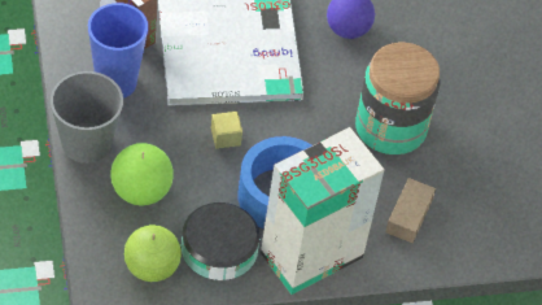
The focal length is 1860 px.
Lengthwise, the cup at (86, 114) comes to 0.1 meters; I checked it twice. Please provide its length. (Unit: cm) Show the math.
Real span = 10.0 cm (from the question)
There's nothing to calculate: the length is 10.0 cm.
